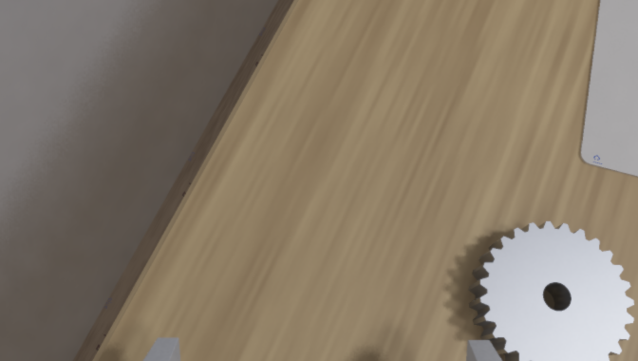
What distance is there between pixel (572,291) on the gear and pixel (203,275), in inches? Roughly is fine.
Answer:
4
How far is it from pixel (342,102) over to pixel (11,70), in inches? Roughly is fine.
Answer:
13
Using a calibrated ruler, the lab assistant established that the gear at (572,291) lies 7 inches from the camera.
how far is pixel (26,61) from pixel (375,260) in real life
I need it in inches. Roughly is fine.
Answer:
15
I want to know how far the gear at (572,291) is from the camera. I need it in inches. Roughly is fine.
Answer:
7
